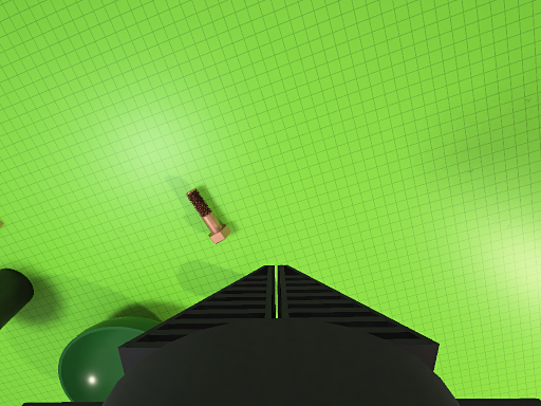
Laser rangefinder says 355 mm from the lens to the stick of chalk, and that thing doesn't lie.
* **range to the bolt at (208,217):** 263 mm
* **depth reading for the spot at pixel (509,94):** 234 mm
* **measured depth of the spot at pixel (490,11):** 216 mm
